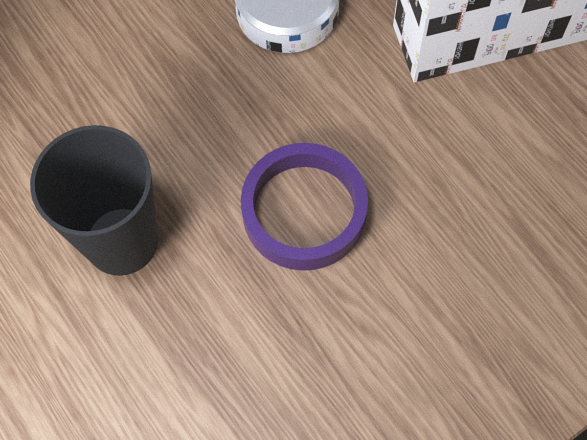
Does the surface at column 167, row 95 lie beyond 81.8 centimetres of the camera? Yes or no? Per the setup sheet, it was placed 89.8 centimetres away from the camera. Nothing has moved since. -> Yes.
